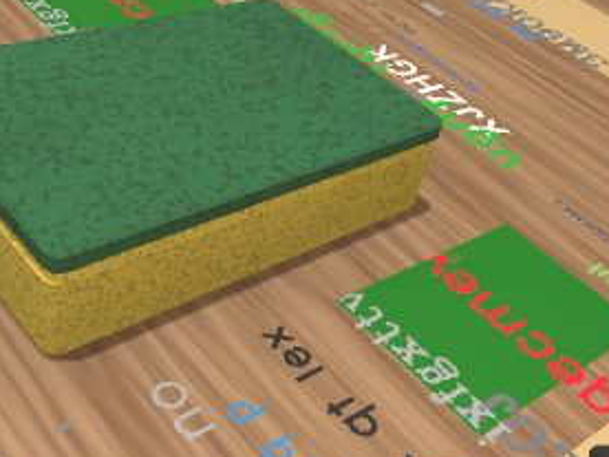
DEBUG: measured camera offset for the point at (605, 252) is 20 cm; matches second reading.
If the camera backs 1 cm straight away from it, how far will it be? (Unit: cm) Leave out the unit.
21

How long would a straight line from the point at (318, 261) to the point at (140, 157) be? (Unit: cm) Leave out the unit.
4.4

